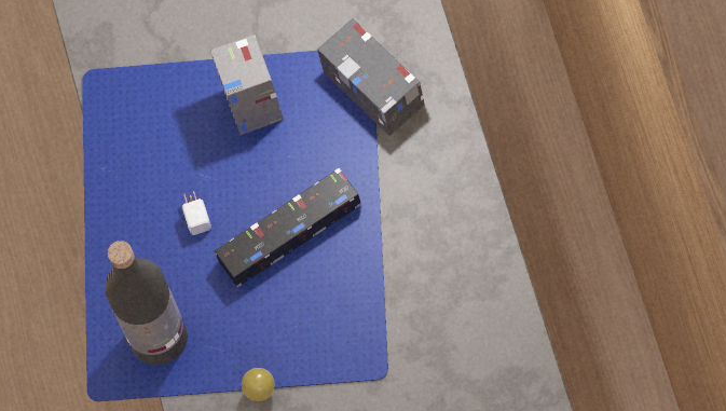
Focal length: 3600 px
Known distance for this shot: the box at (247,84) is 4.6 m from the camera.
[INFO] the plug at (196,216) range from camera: 4.64 m
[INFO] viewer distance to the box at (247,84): 4.6 m
